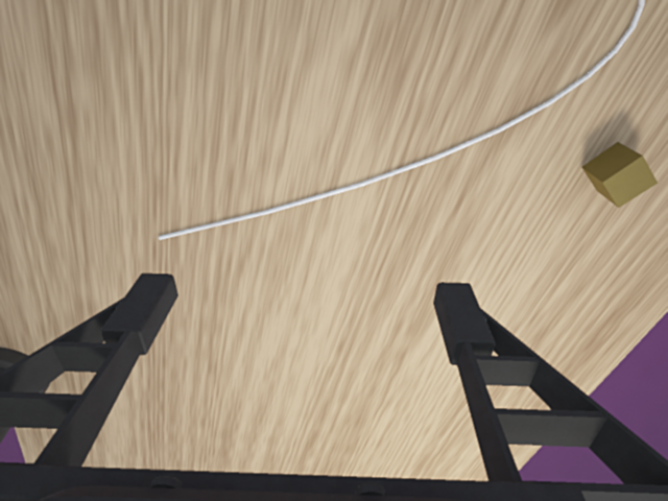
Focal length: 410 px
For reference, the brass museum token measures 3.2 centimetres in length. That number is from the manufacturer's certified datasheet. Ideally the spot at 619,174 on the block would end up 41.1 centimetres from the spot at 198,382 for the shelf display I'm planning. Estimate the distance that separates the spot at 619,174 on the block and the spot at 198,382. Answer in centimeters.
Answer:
50
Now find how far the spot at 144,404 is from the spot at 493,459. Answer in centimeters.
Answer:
55.7
